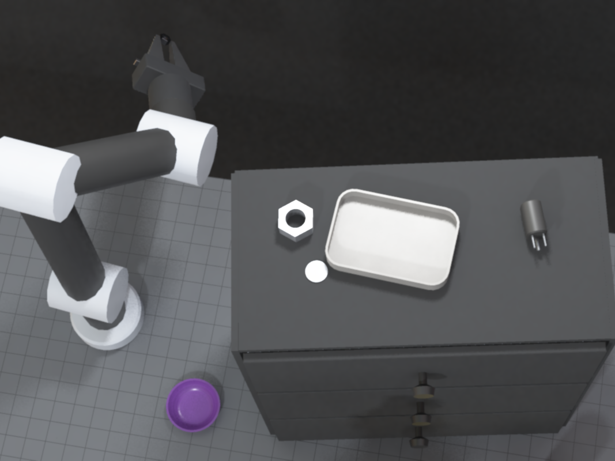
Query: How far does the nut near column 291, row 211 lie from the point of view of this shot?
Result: ~5.1 feet
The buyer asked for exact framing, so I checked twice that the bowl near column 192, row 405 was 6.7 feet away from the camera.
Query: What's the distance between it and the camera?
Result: 6.7 feet
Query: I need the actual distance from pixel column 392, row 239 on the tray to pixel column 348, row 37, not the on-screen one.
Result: ~2.2 feet
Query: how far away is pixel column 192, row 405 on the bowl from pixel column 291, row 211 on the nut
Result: ~1.9 feet
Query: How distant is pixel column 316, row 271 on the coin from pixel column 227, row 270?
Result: ~1.9 feet
